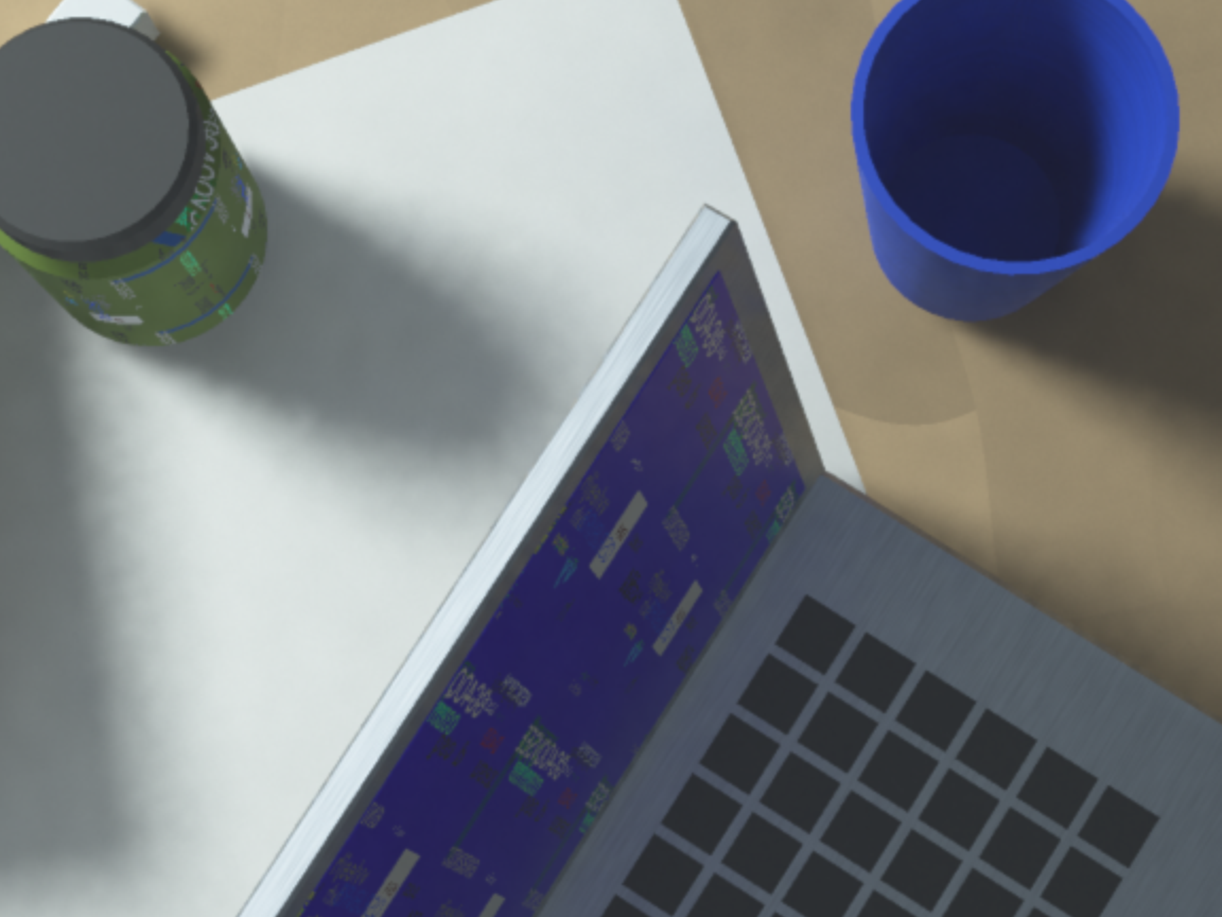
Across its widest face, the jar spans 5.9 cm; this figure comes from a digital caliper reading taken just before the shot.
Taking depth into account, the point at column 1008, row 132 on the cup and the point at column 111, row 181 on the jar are 23.8 cm apart.
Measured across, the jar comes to 5.9 cm.
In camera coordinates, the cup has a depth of 71.9 cm.
